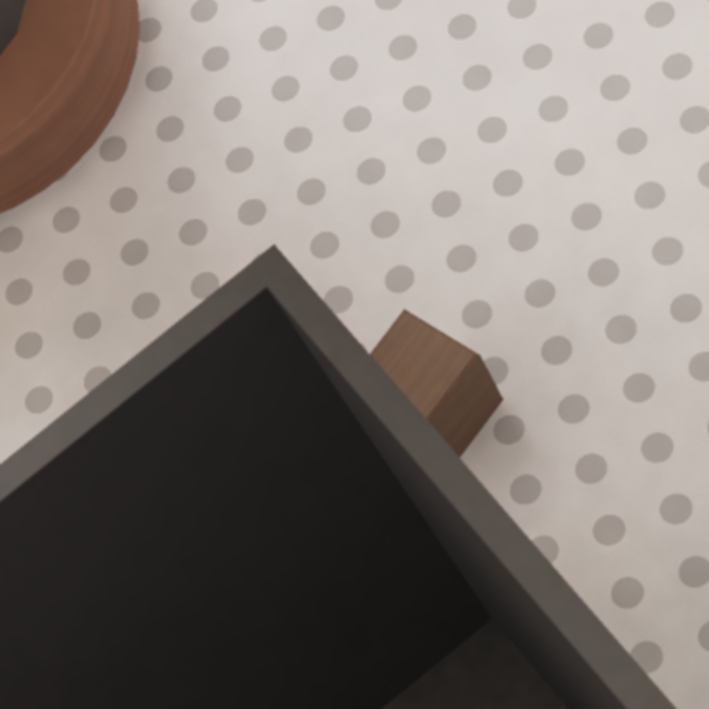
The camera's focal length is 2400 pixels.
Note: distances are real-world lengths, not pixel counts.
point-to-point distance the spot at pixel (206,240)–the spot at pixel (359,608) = 17.9 cm
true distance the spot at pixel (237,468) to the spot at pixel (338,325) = 6.5 cm
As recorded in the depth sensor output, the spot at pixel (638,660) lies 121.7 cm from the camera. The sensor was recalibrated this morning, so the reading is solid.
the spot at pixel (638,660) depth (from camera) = 121.7 cm
